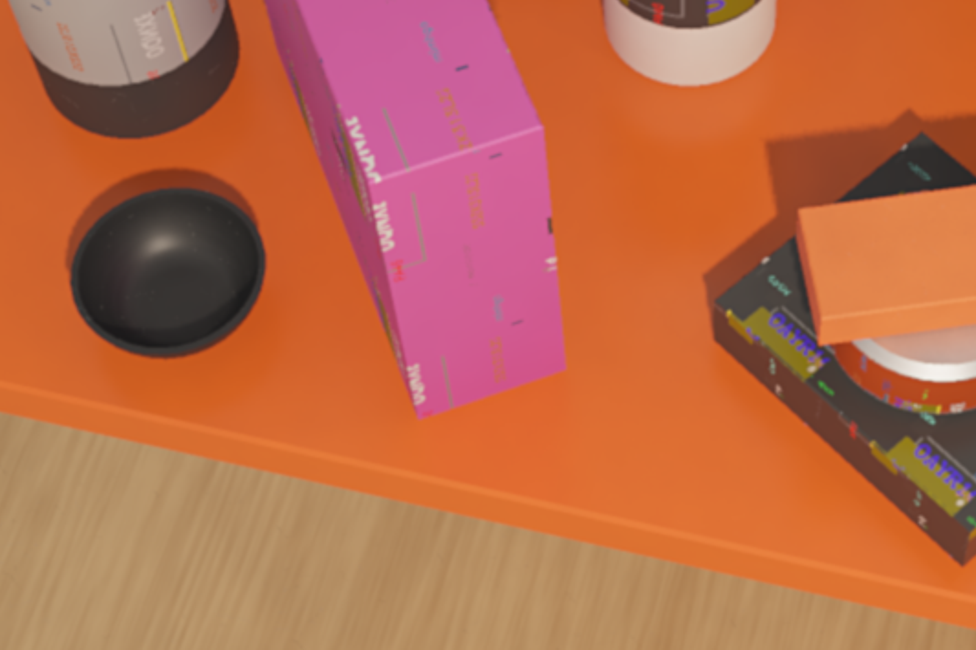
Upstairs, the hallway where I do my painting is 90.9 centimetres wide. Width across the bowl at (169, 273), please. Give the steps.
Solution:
Distance from the camera ≈ 98.4 cm
Edge pixels: (103, 338), (236, 205)
Apparent span = √((236 - 103)² + (338 - 205)²) = 188 px
Focal length ≈ 2410 px
Real span = distance from the camera · apparent span / focal length = 98.4 · 188 / 2410 = 7.7 cm
